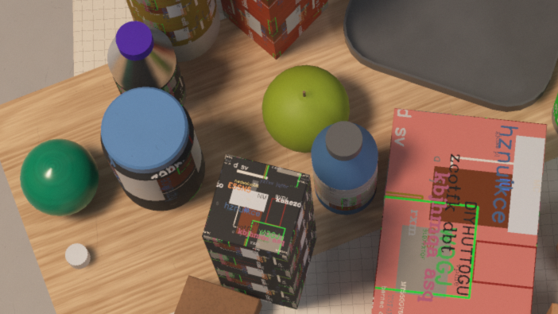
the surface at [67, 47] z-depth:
2.46 m
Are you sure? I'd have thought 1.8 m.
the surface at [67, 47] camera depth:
2.46 m
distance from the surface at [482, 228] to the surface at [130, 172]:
0.3 m
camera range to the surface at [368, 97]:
1.44 m
